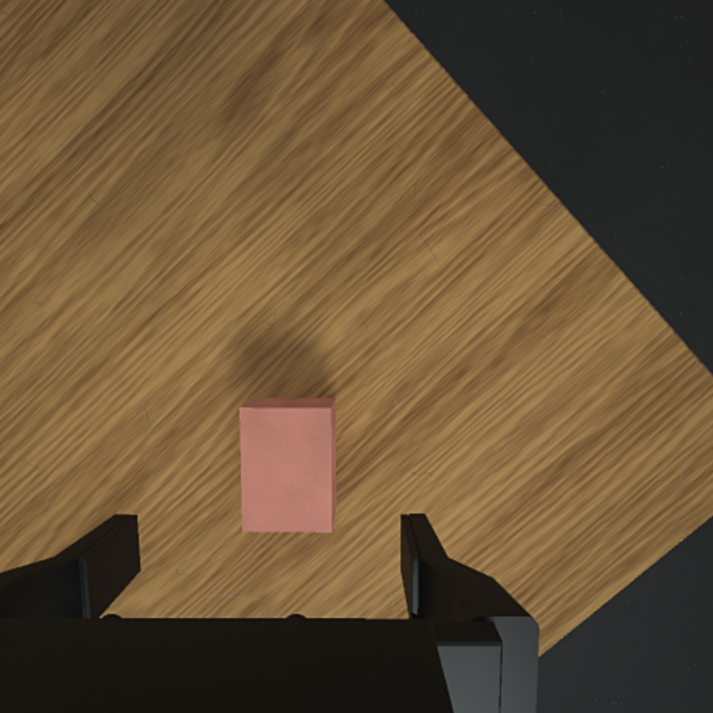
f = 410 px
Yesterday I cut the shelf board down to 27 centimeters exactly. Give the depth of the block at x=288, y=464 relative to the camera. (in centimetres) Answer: 16.9 cm
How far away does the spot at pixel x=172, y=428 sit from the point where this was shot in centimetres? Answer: 19.8 cm
